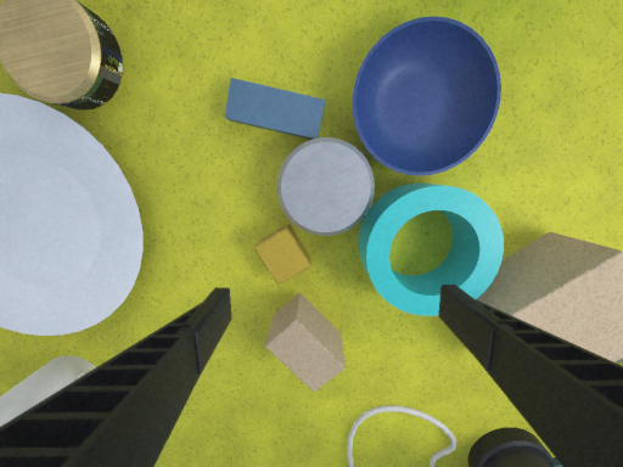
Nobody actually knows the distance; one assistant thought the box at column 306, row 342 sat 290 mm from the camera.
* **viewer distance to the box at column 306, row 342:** 247 mm.
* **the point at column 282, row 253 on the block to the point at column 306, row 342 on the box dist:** 82 mm.
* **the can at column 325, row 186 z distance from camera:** 239 mm.
